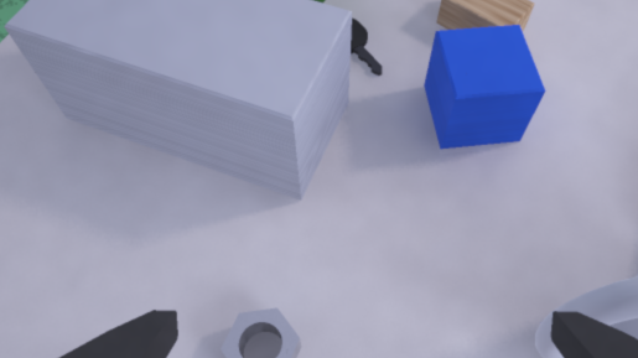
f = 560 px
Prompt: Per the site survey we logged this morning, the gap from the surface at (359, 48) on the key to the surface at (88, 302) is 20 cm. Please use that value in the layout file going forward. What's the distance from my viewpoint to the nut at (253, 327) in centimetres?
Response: 24.1

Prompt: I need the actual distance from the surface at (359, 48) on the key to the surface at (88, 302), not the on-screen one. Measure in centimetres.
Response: 20

